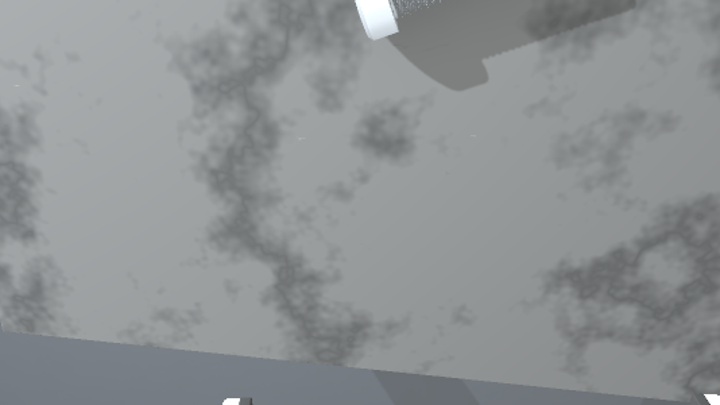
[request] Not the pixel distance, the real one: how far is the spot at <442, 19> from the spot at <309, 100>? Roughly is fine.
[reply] 8 cm
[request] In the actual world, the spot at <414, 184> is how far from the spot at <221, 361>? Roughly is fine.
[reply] 131 cm
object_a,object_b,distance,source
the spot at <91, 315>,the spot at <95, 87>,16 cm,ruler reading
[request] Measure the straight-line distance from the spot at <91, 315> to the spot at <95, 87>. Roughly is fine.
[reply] 16 cm
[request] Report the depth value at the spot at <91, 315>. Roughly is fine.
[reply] 43 cm
